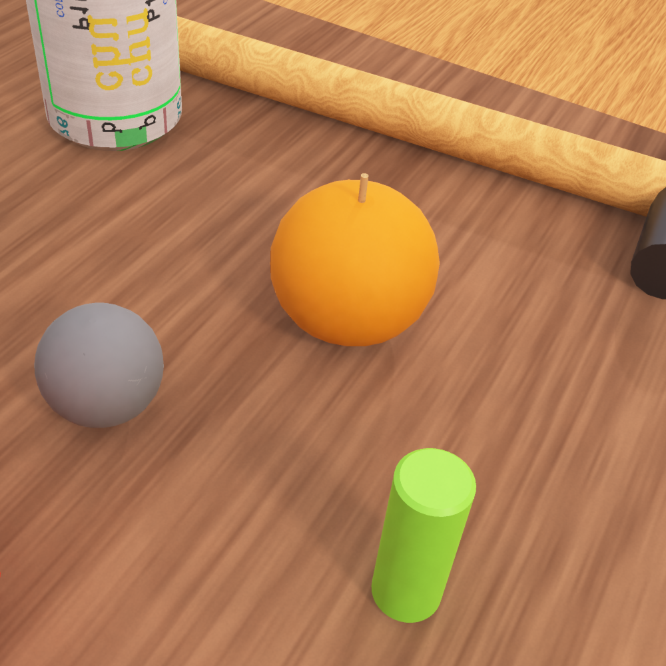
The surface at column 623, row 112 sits 1.87 m from the camera.
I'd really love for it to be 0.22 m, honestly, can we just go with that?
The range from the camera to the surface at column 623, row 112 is 1.87 m.
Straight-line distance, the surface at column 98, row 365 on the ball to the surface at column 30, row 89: 0.22 m.
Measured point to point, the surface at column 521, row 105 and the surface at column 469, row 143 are 0.07 m apart.
